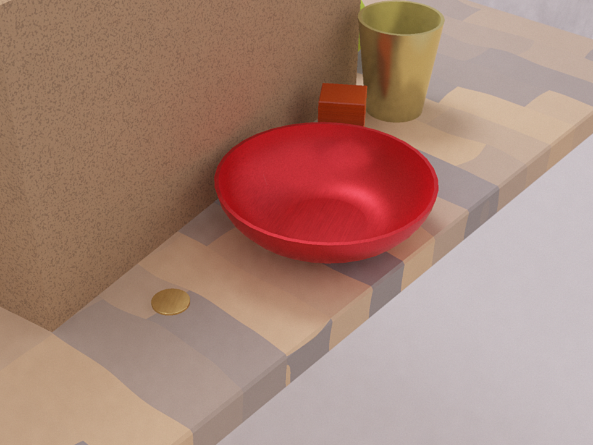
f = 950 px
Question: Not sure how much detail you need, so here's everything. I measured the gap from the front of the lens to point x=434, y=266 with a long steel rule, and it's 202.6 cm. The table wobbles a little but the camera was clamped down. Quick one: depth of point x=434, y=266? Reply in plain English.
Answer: Point x=434, y=266 sits 202.6 cm from the camera.

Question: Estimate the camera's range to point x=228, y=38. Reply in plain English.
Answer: Point x=228, y=38 has a depth from the camera of 67.7 cm.

